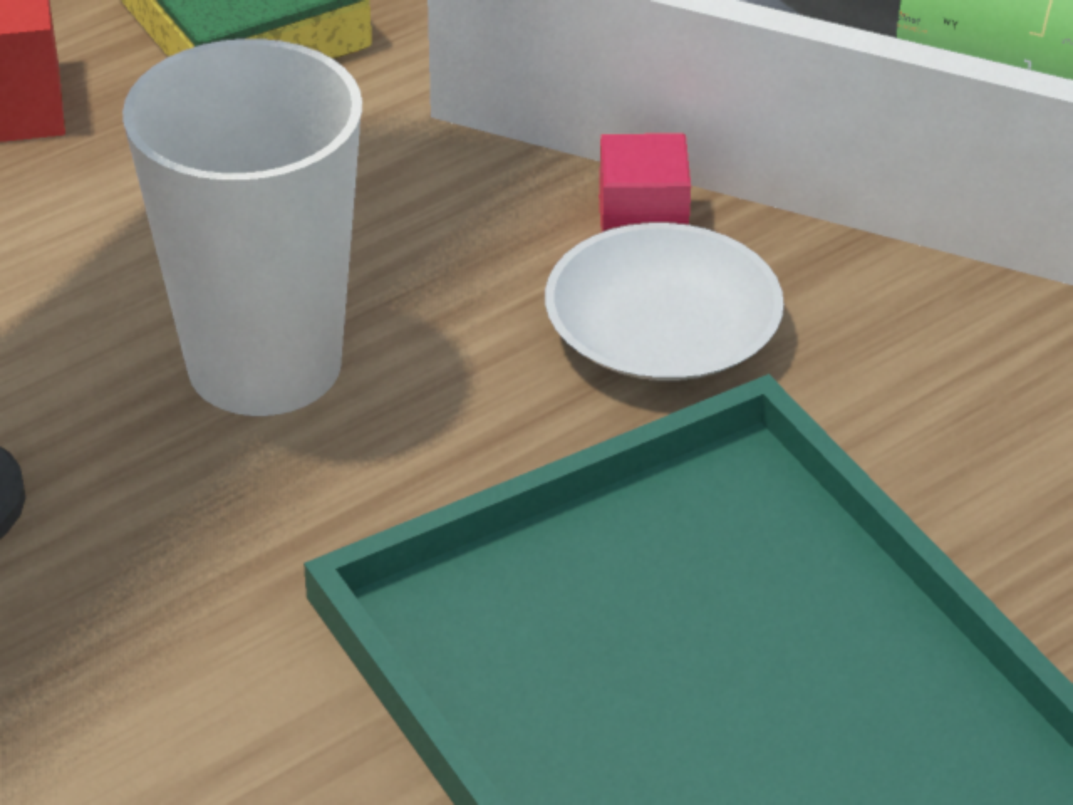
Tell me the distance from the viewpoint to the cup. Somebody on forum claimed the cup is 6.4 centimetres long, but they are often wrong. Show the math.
Physical size: about 12.0 cm
Endpoints: (224, 41), (316, 398)
Apparent size = sqrt((316 - 224)^2 + (398 - 41)^2) = 369 px
Focal length: about 2560 px
Depth = focal length * physical size / apparent size = 2560 * 12.0 / 369 = 83.3 cm
